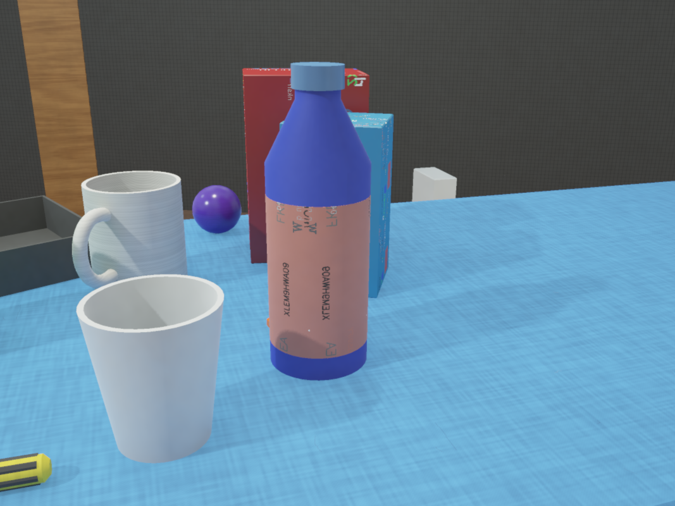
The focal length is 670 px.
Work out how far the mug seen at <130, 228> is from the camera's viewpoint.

49.1 cm

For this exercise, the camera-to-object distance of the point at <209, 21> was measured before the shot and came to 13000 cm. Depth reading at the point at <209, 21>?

I think there's been a mix-up: it looks like 372.2 cm, not 13000 cm.

